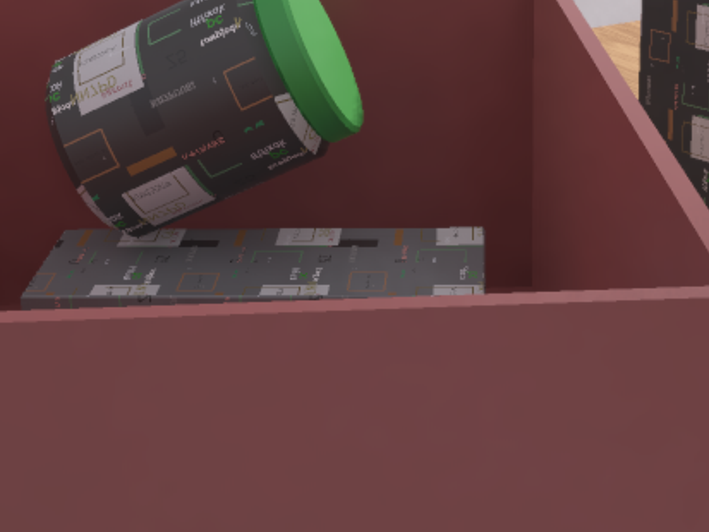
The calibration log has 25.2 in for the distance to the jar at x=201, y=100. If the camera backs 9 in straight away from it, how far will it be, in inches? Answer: 34.2
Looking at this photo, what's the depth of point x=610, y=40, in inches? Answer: 50
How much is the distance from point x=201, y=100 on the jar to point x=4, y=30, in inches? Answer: 6.3
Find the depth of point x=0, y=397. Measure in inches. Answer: 15.2
